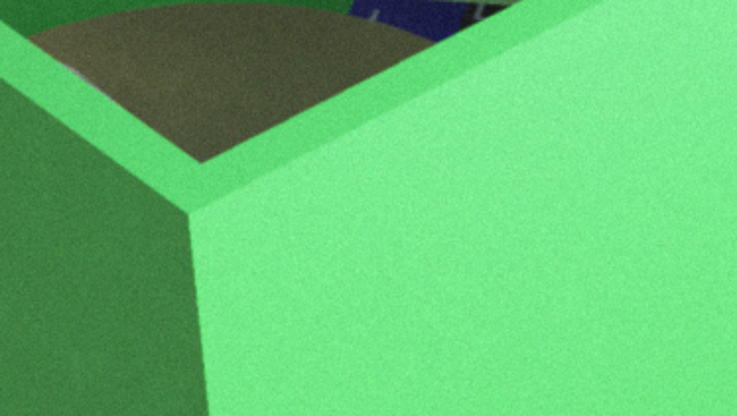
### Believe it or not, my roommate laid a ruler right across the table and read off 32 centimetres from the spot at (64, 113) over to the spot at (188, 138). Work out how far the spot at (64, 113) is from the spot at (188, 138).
32 centimetres.

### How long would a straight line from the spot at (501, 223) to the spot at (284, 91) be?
30.1 centimetres.

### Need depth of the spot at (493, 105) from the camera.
84.1 centimetres.

